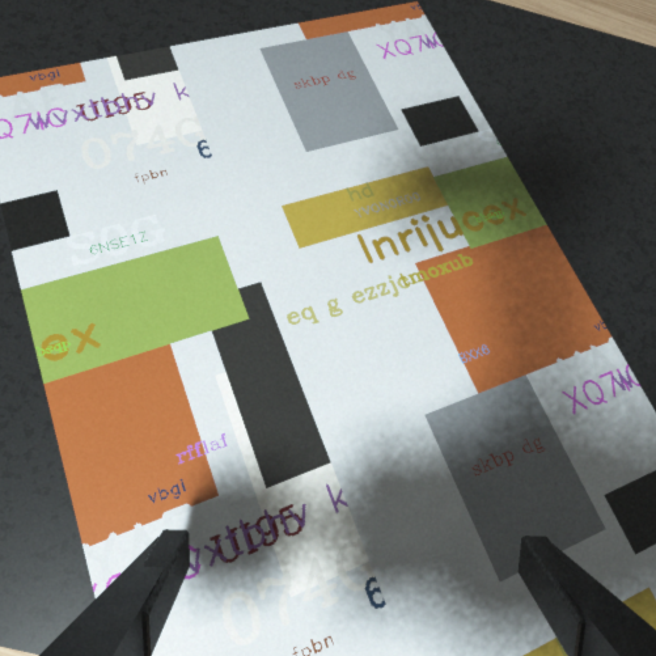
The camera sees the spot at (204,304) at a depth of 7.5 in.
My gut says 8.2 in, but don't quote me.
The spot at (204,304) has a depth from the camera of 7.5 in.
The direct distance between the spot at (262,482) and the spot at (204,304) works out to 2.7 in.
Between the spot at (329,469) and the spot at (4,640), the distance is 4.3 in.
